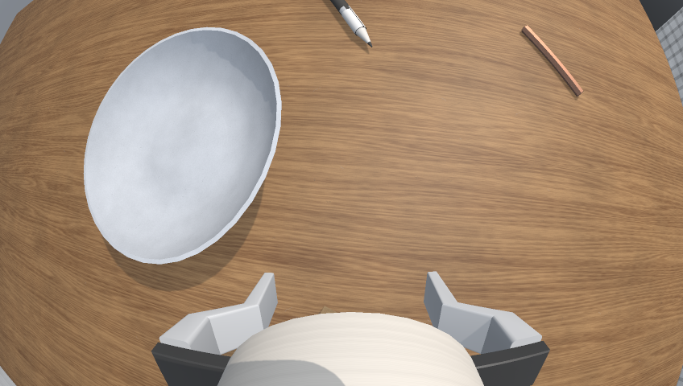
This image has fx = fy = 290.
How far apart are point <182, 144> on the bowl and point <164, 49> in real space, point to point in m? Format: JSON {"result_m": 0.086}
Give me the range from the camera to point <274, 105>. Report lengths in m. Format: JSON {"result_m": 0.174}
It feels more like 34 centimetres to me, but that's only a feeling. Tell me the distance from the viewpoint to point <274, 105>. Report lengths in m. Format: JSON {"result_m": 0.174}
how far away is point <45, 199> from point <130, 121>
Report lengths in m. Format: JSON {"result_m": 0.18}
